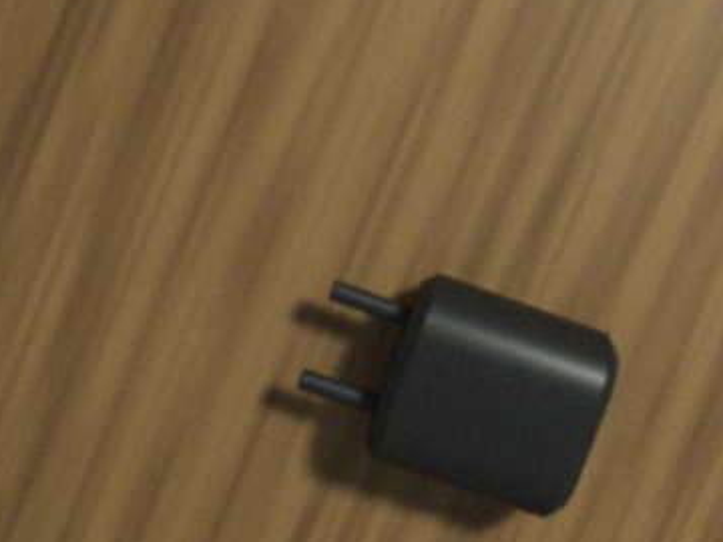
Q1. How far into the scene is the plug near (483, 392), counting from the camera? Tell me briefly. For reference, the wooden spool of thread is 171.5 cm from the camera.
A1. In camera coordinates, the plug near (483, 392) has a depth of 19.6 cm.

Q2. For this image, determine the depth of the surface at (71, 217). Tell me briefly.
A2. Seen from the camera, the surface at (71, 217) lies at a depth of 22.4 cm.

